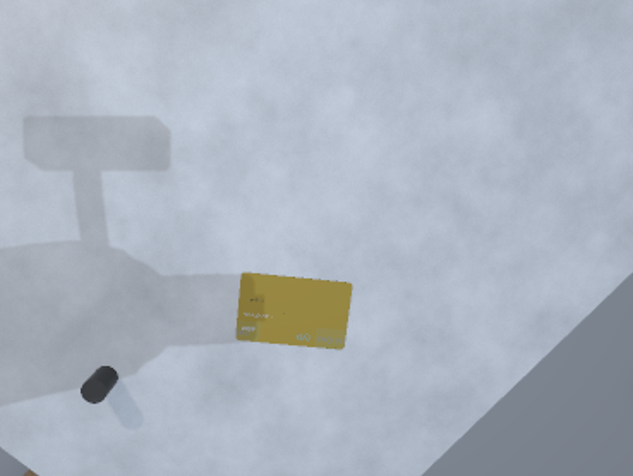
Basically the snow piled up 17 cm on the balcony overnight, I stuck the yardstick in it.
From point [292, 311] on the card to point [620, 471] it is 157 cm.
